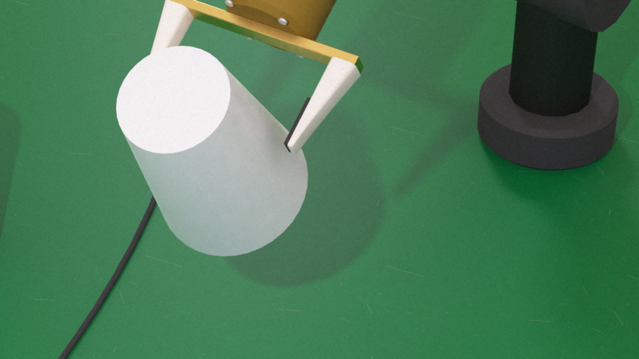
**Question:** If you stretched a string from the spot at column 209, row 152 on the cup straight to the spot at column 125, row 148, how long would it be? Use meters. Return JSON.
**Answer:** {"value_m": 0.382}

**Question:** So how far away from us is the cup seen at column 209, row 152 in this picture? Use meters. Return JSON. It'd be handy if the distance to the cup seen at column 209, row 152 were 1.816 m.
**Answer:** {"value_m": 0.921}

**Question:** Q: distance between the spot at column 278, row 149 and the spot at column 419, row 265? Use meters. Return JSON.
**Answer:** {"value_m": 0.244}

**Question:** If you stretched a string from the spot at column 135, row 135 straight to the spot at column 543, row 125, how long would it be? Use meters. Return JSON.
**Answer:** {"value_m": 0.423}

